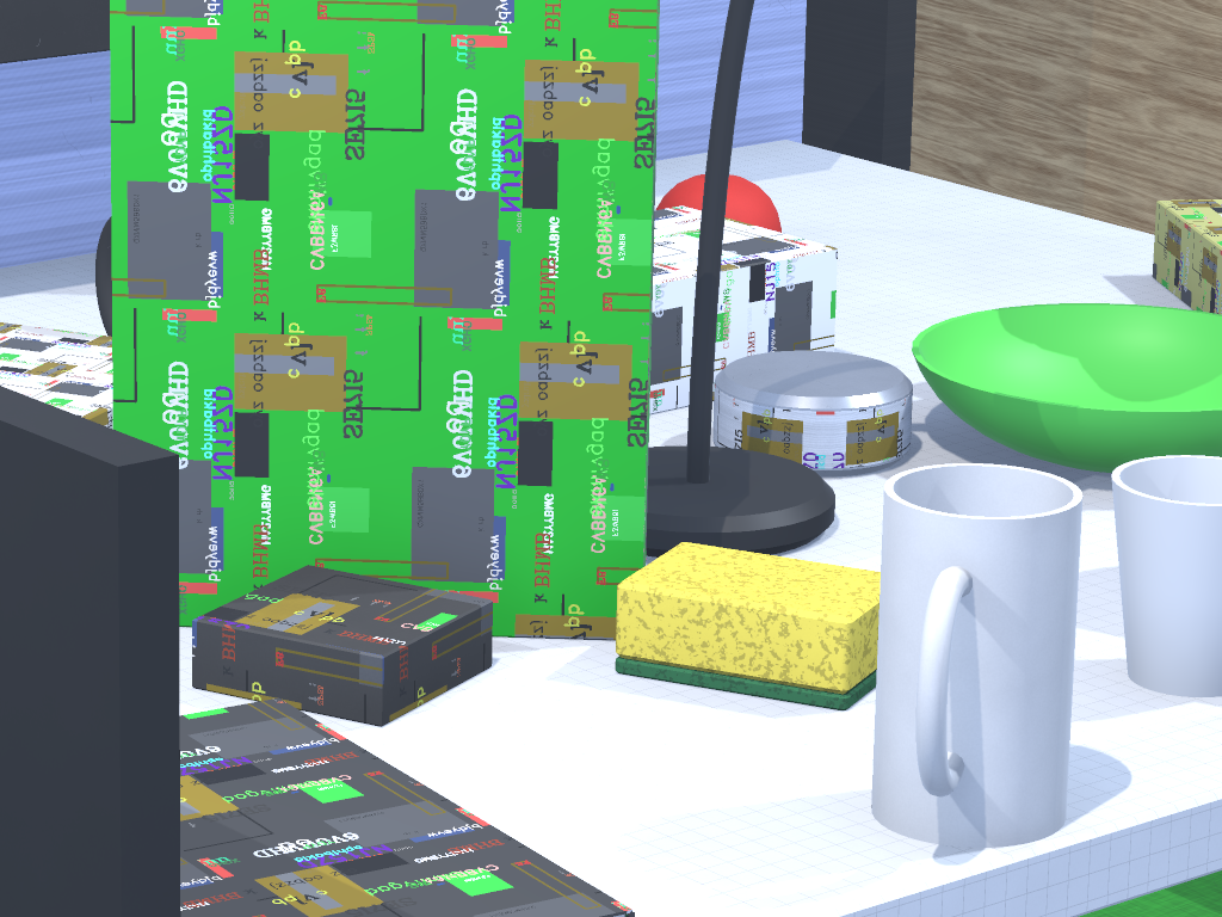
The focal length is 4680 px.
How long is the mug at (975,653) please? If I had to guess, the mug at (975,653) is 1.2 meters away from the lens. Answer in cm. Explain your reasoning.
Depth ≈ 157.4 cm
Edge pixels: (969, 847), (984, 464)
Apparent size = √((984 - 969)² + (847 - 464)²) = 383 px
True size = depth · apparent size / focal length = 157.4 · 383 / 4680 = 12.9 cm
